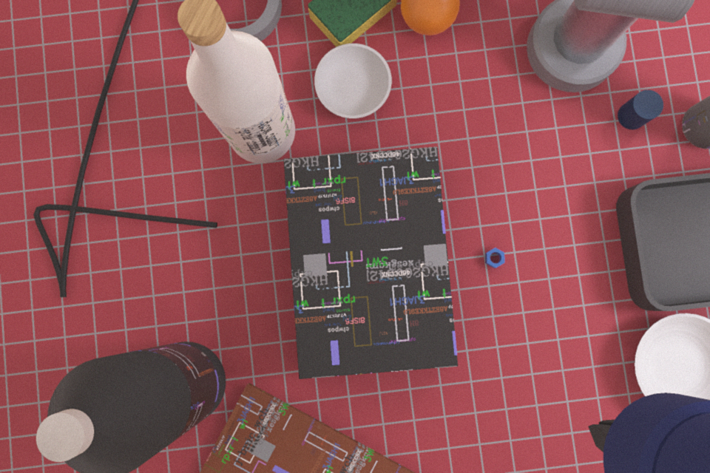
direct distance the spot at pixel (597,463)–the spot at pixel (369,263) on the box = 32.9 centimetres.
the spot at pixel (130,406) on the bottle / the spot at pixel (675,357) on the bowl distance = 56.5 centimetres.
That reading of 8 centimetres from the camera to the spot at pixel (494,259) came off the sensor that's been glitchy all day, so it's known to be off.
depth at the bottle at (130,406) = 47.5 centimetres.
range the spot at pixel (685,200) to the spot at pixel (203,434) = 58.7 centimetres.
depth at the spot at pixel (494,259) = 74.5 centimetres.
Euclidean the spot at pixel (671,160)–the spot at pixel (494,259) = 22.9 centimetres.
